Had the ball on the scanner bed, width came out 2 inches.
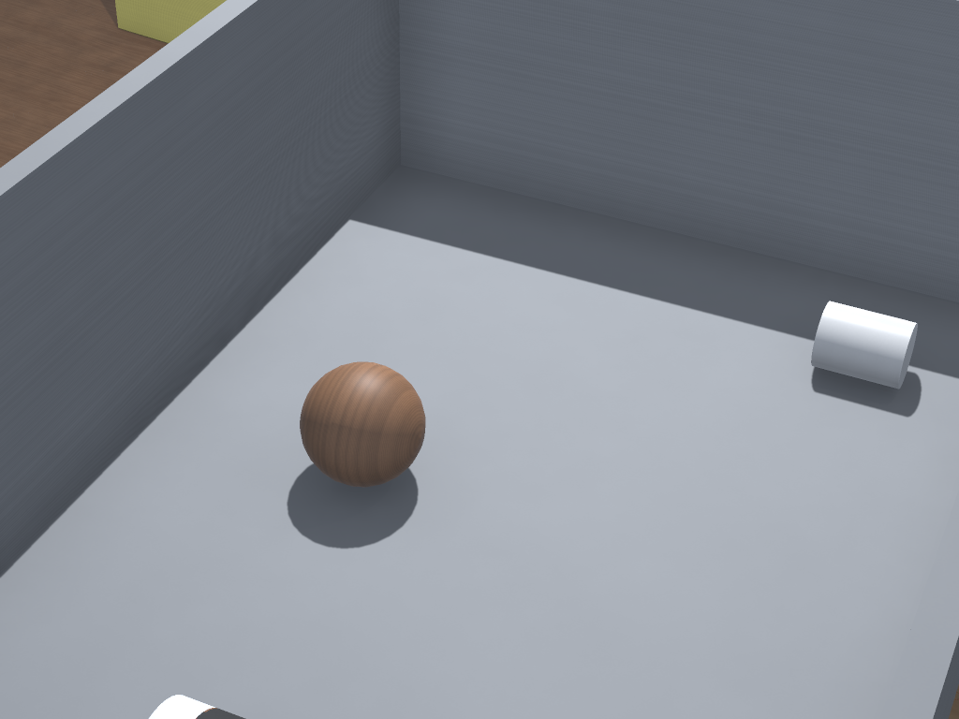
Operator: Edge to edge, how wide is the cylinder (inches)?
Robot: ~1.2 inches
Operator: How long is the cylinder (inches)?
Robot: ~1.7 inches
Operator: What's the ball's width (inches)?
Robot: 2 inches
